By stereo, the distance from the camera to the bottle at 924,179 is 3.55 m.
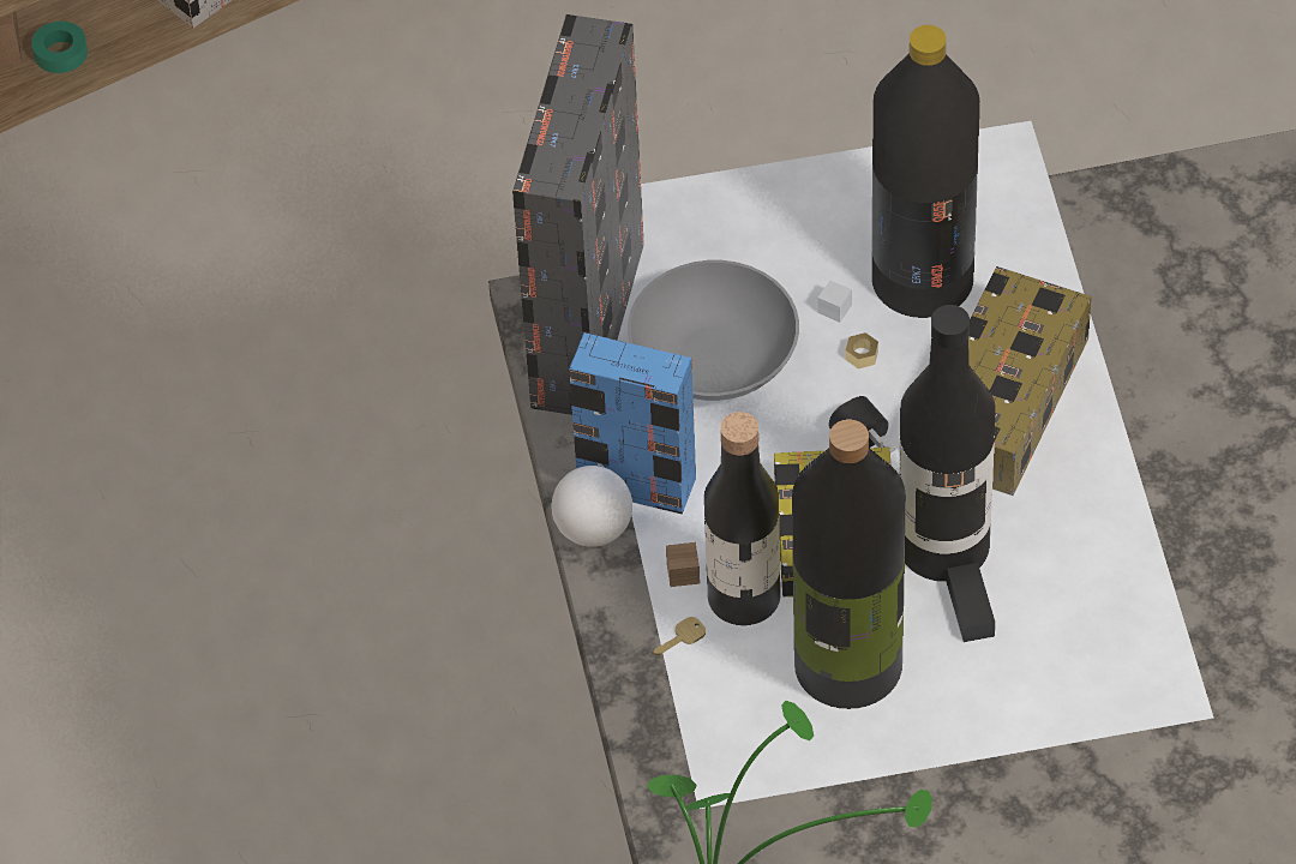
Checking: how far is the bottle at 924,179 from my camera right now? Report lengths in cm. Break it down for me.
Distance from the camera = 355.0 cm (from the question)
No estimate is needed, so the answer is 355.0 cm.
